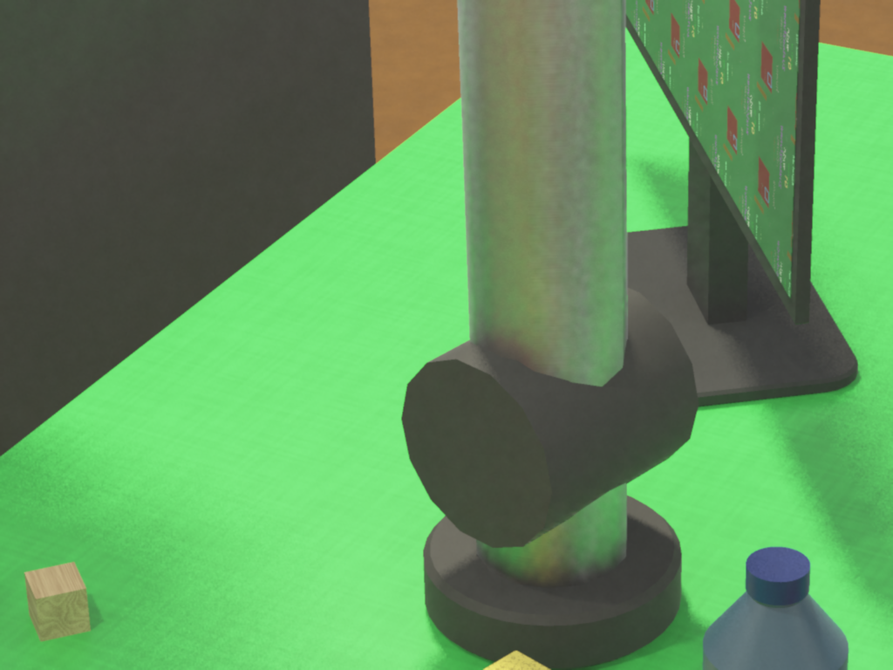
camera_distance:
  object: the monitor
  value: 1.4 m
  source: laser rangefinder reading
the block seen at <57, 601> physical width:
0.03 m
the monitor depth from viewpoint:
1.4 m
